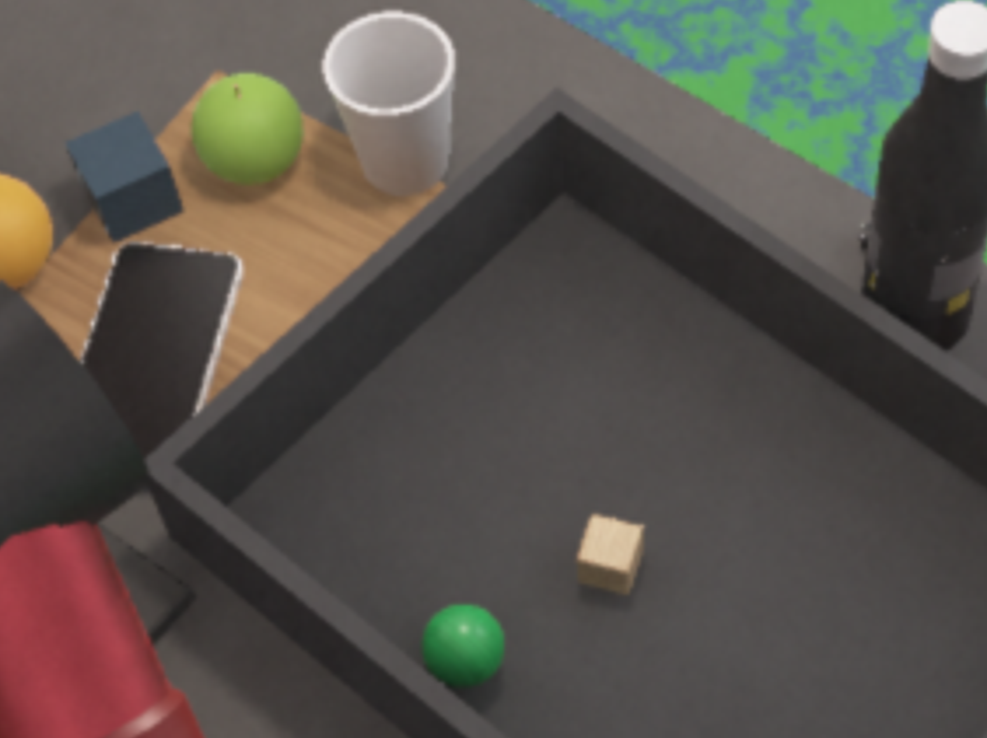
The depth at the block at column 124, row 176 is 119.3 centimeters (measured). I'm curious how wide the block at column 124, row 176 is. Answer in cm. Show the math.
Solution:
Depth ≈ 119.3 cm (given)
Edges: (85, 194), (162, 160)
Span in pixels = sqrt((162 - 85)^2 + (194 - 160)^2) = 84 px
Focal length ≈ 2200 px
Actual span = depth * span in pixels / focal length = 119.3 * 84 / 2200 = 4.6 cm
